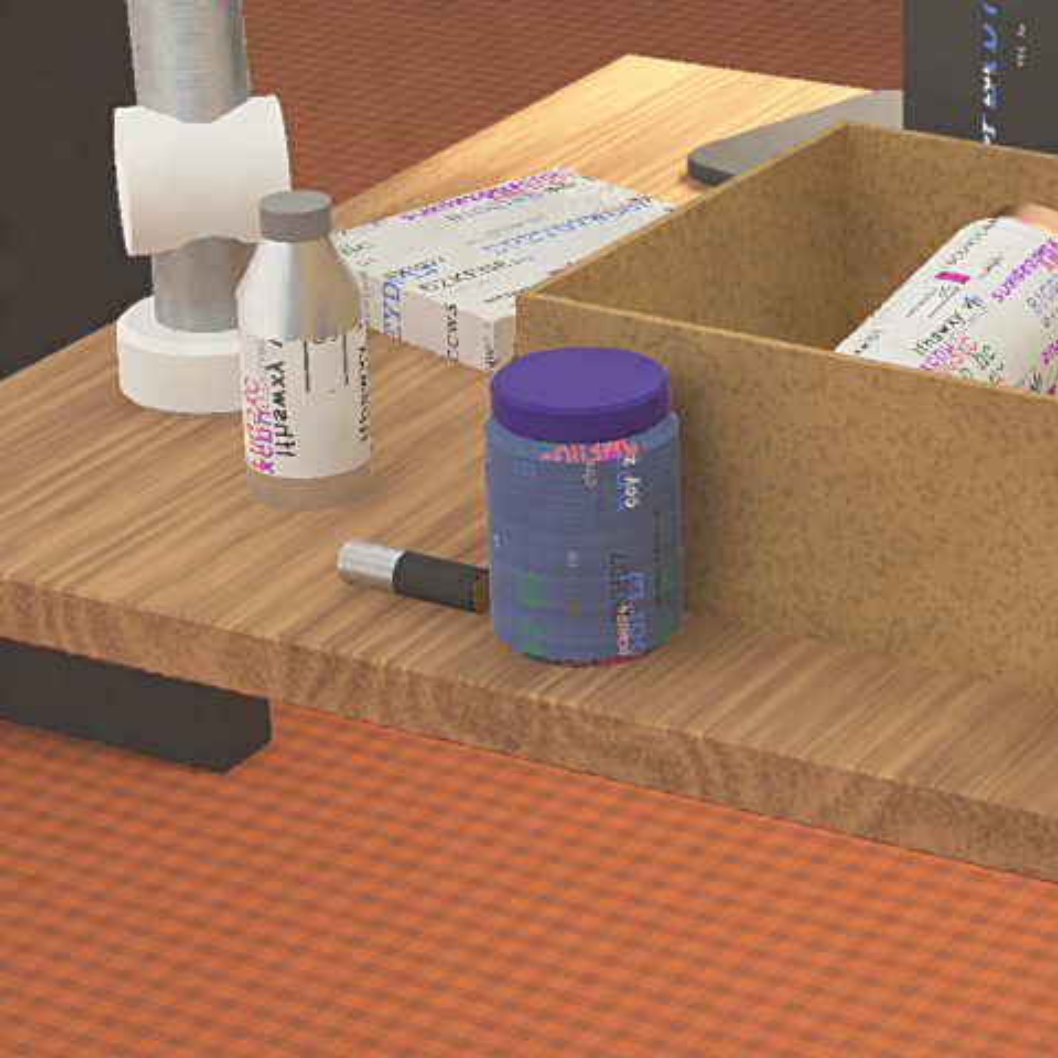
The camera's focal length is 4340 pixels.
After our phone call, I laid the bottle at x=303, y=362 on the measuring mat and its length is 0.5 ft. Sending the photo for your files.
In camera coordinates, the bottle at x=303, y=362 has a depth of 6.7 ft.
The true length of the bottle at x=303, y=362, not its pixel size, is 0.5 ft.
